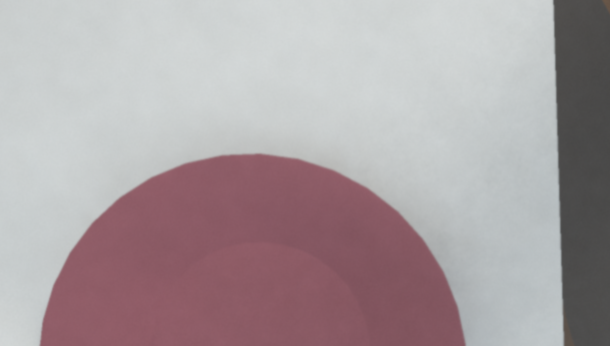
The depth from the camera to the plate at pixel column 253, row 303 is 16.2 centimetres.
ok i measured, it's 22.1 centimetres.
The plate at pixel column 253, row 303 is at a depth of 22.1 centimetres.
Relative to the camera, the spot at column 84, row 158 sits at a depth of 24 centimetres.
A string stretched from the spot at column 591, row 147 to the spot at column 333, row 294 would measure 17.1 centimetres.
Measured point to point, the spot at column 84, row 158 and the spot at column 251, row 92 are 10.6 centimetres apart.
